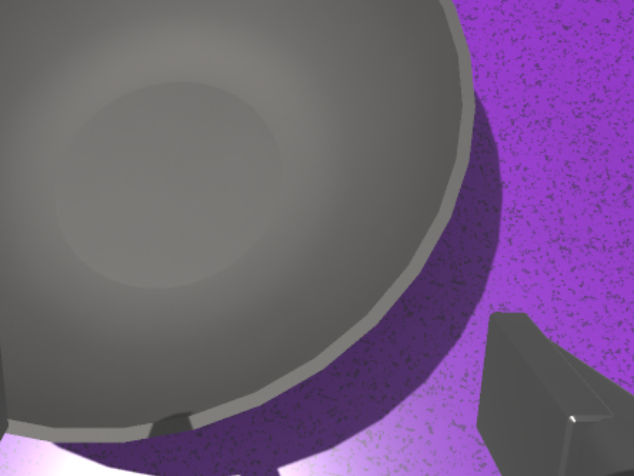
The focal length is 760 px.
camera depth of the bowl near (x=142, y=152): 24 cm.
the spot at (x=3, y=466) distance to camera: 21 cm.
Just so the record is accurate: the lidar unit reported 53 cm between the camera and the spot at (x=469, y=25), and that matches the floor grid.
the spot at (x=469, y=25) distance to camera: 53 cm.
